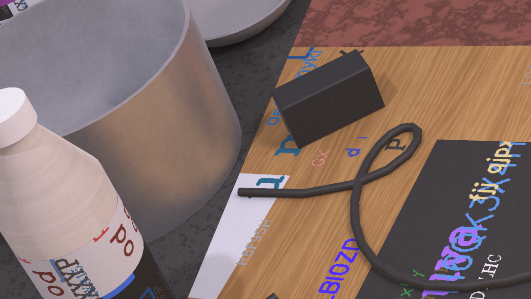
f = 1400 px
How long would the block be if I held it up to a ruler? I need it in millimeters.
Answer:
61 mm
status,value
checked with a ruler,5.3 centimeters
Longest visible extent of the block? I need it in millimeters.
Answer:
53 mm
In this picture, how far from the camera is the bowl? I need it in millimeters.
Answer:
888 mm
